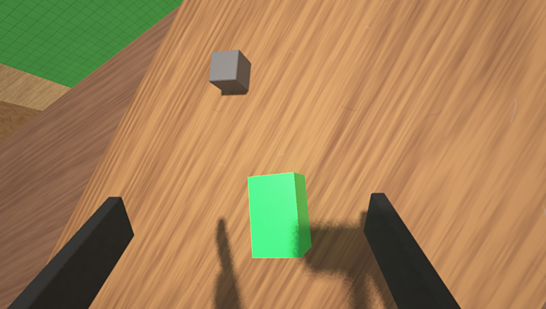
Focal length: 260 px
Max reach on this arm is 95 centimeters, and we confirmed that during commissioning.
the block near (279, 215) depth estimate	15.7 centimeters.
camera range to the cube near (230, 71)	19.2 centimeters.
